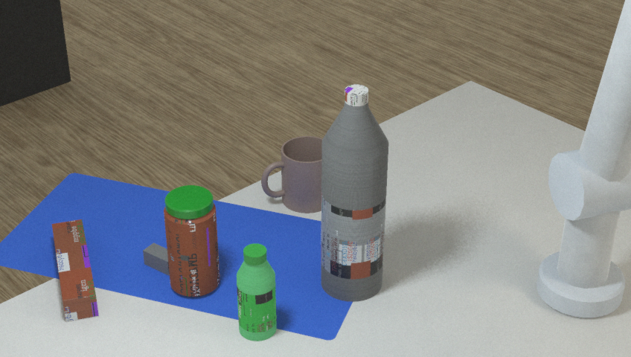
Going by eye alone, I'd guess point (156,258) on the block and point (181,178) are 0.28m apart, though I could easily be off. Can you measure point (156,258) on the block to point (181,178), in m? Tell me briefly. Around 1.69m, point to point.
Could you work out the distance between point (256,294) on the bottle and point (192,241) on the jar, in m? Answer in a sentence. The distance is about 0.13m.
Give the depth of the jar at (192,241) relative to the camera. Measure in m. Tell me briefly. 1.42m.
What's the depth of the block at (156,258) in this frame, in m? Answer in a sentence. It's roughly 1.52m from the lens.
